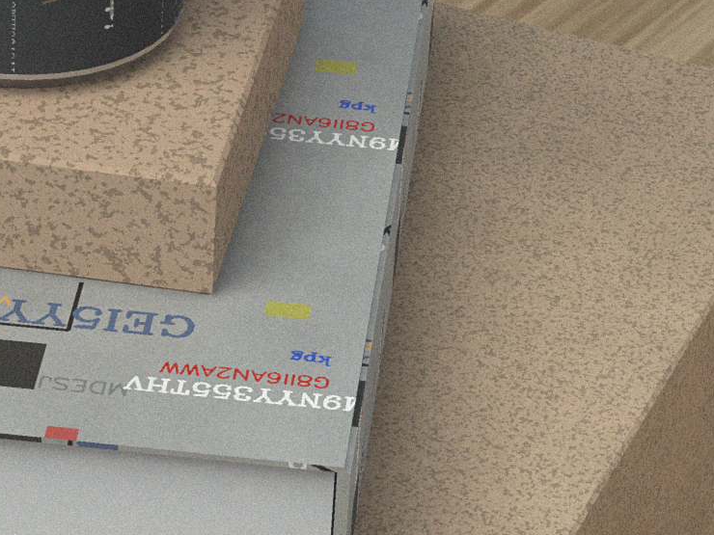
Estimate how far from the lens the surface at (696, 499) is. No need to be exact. around 74 centimeters
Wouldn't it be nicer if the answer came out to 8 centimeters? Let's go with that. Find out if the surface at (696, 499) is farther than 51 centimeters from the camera yes
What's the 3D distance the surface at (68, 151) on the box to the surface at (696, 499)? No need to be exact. around 15 centimeters
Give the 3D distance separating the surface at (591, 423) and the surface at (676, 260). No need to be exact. around 5 centimeters
